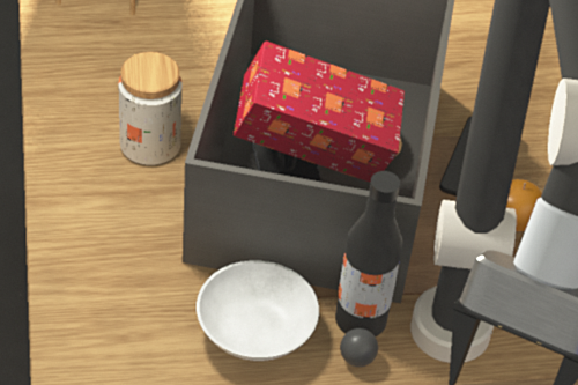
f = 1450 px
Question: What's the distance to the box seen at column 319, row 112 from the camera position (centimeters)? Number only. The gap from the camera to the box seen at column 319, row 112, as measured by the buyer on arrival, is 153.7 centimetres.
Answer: 153.7

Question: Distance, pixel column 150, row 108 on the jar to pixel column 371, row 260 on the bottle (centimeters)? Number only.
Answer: 34.2

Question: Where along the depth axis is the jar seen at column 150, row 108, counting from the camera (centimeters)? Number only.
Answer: 166.2

